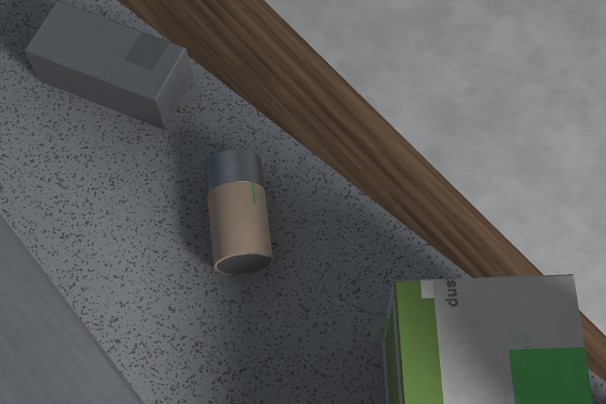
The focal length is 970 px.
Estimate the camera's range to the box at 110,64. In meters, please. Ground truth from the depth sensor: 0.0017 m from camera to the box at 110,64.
I think there's been a mix-up: it looks like 0.447 m, not 0.0017 m.
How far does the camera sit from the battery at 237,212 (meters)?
0.42 m
